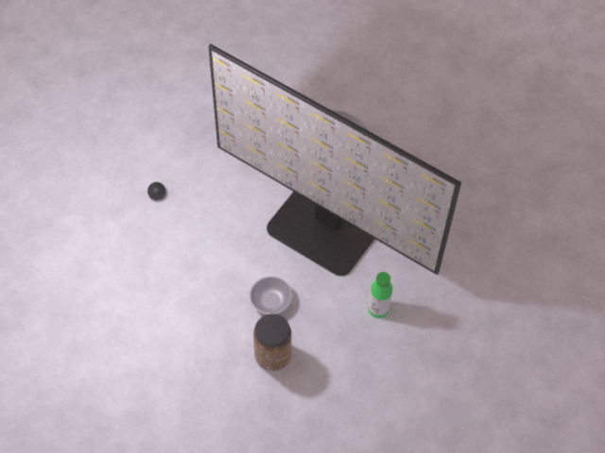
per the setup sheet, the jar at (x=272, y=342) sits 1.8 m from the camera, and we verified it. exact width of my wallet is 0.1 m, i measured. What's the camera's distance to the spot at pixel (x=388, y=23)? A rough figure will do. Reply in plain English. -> 2.3 m.
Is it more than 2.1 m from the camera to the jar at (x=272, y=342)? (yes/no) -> No.
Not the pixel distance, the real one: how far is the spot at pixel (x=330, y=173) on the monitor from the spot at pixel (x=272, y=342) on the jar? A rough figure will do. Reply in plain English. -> I get 0.3 m.
